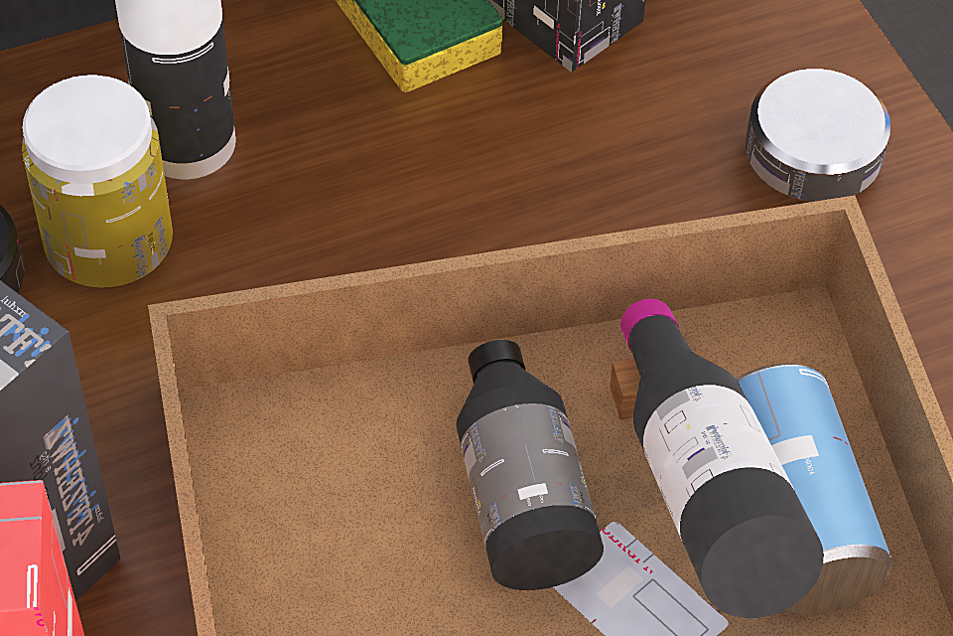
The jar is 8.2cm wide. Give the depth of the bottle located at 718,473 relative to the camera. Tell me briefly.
That's 115.5cm.
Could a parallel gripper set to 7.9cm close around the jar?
nope
